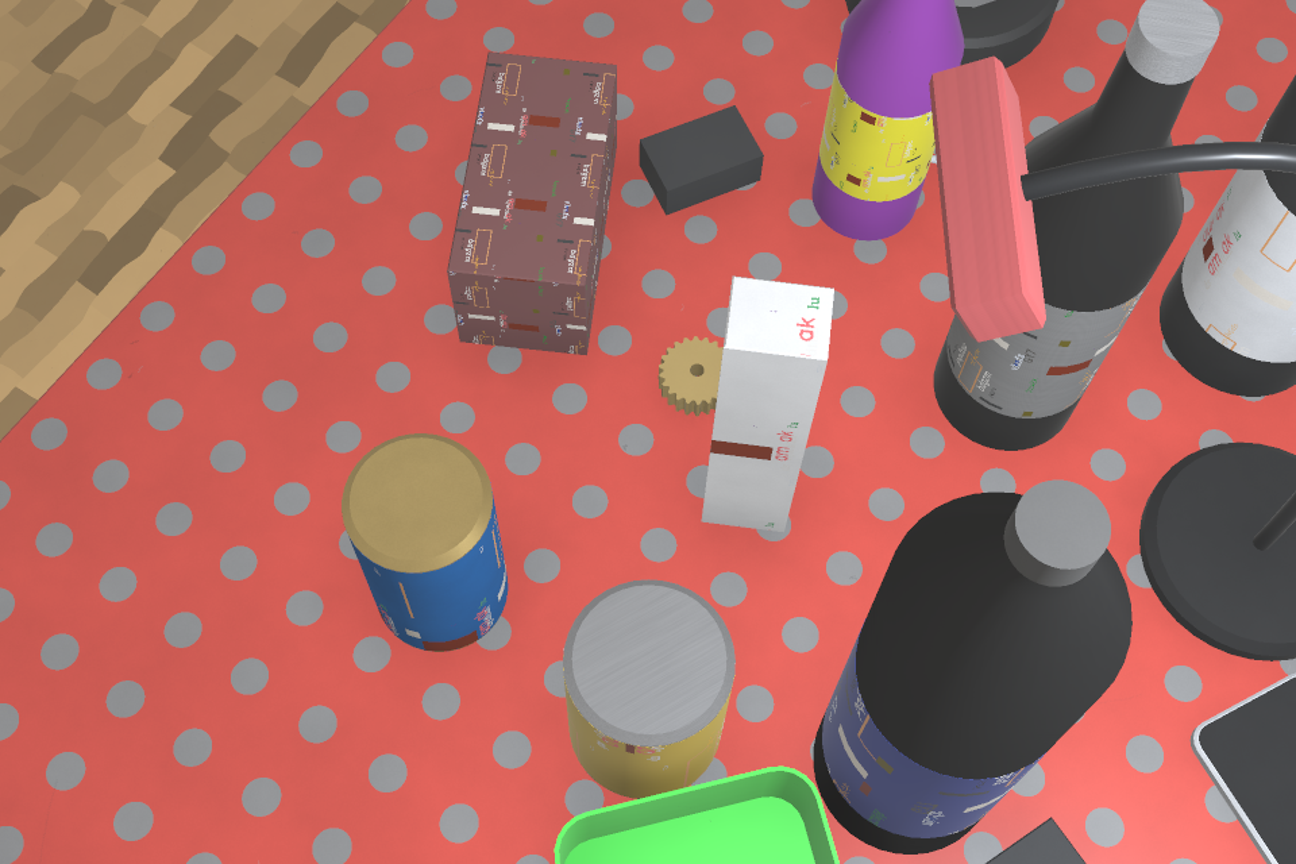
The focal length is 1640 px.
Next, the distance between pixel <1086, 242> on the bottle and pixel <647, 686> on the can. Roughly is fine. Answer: 10 inches
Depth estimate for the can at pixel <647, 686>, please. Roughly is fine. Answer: 27 inches
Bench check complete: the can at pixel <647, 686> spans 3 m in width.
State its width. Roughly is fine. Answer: That 3 m doesn't fit this picture. I'd estimate 3 inches.
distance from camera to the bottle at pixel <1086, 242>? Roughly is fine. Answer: 27 inches
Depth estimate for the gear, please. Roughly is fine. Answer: 34 inches
